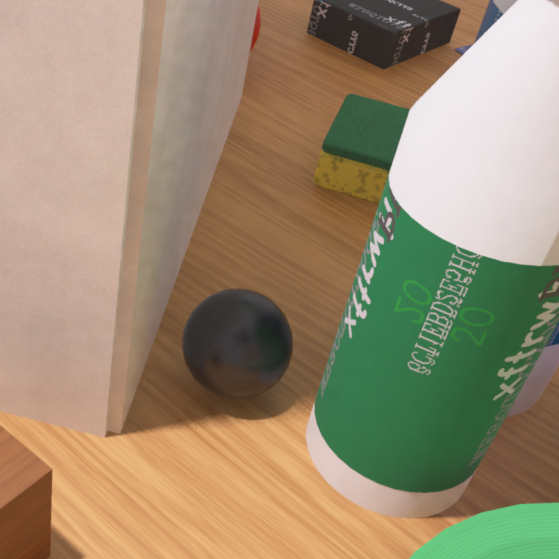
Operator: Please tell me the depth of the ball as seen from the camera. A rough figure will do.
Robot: 0.3 m.
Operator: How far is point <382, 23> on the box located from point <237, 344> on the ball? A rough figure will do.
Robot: 0.36 m.
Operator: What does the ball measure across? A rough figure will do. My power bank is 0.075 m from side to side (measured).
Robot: 0.04 m.
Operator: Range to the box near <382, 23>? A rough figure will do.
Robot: 0.58 m.
